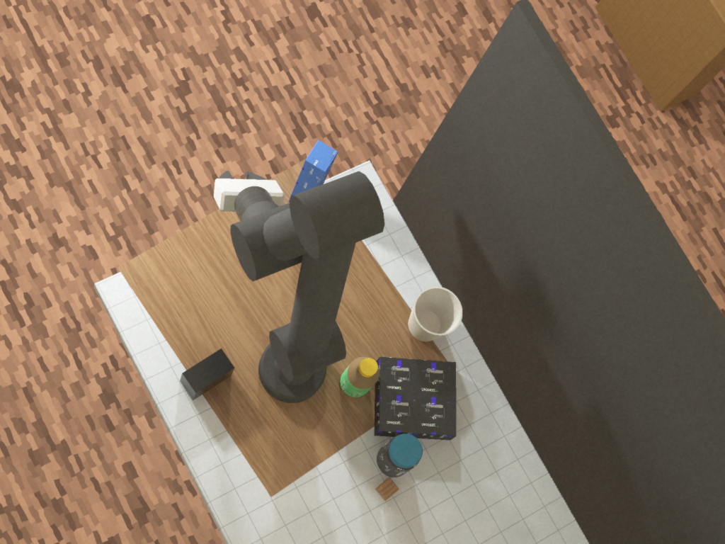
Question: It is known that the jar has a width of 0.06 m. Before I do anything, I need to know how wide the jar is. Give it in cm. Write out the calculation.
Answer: Actual size = 6.0 cm (from the question)
Answer: 6.0 cm
